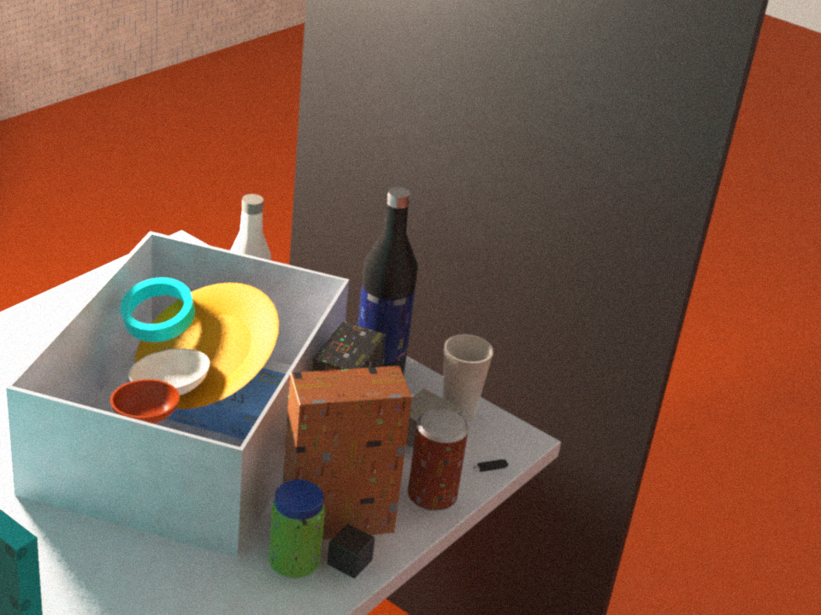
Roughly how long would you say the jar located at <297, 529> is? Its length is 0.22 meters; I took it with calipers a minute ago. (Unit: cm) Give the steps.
Real span ≈ 22.0 cm (as stated)
There's nothing to calculate: the length is 22.0 cm.
